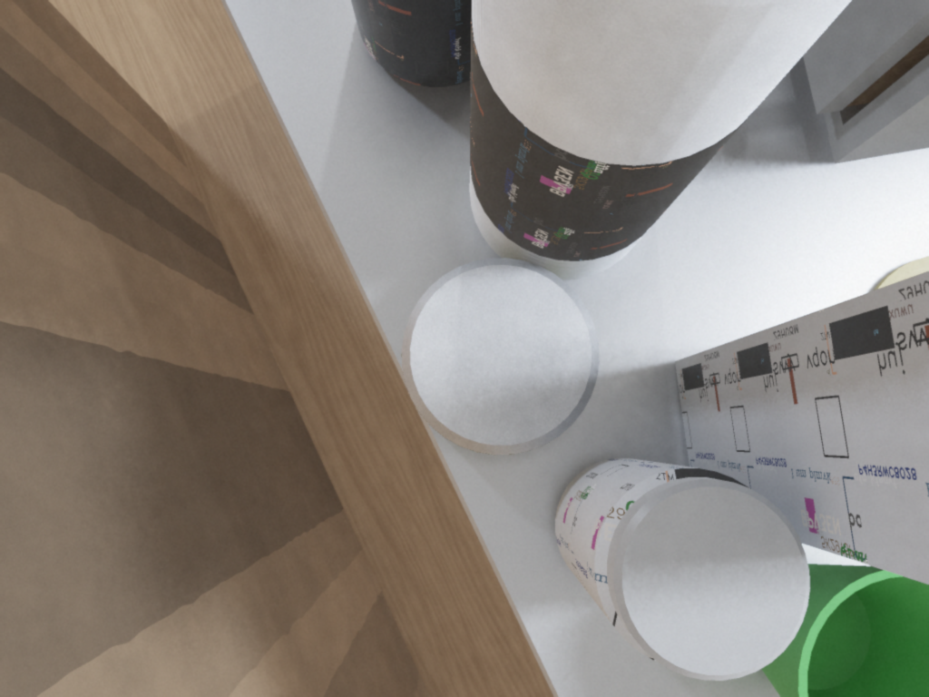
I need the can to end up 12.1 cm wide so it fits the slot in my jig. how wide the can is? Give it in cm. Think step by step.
Depth ≈ 32.3 cm
Edge pixels: (402, 356), (599, 356)
Apparent size = 599 − 402 = 197 px
Focal length ≈ 760 px
Actual size = depth × apparent size ÷ focal length = 32.3 × 197 ÷ 760 = 8.4 cm
